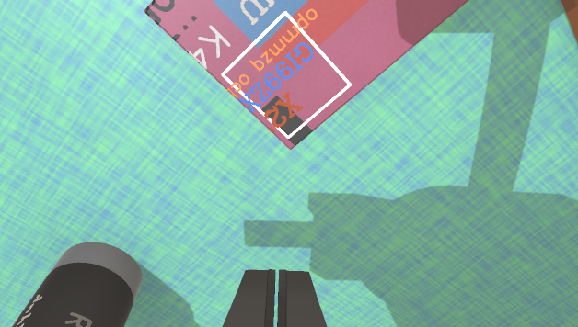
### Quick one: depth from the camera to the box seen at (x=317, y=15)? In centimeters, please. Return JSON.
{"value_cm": 11.2}

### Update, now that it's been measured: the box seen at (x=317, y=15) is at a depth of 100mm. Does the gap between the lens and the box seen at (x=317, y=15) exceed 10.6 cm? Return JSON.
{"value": false}

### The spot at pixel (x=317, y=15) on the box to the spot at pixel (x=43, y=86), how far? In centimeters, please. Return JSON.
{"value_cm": 11}

